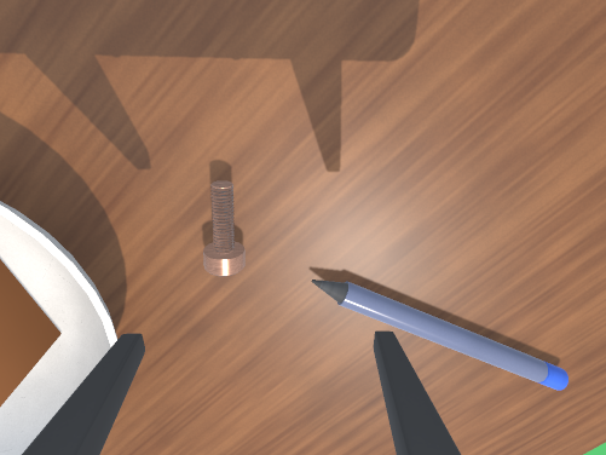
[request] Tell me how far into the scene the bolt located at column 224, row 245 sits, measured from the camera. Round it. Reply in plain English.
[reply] Roughly 6 inches.
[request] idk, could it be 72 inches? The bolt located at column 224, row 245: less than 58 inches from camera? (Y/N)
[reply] Y.
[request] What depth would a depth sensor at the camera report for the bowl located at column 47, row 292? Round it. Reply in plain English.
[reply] It's roughly 6 inches from the lens.
